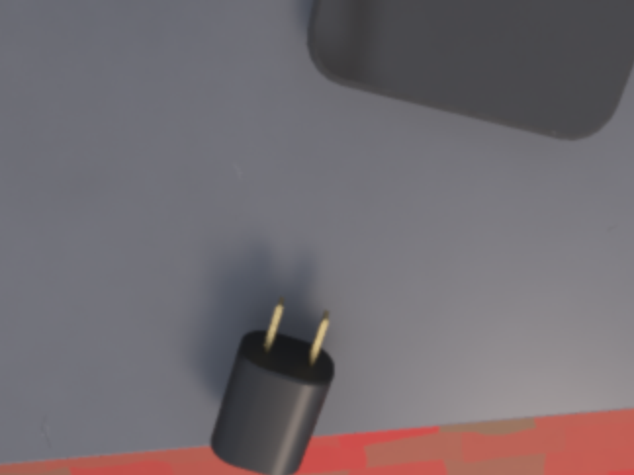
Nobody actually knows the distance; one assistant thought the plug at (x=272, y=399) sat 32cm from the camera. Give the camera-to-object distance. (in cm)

19.9

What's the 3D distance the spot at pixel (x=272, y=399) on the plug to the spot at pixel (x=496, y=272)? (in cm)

7.1

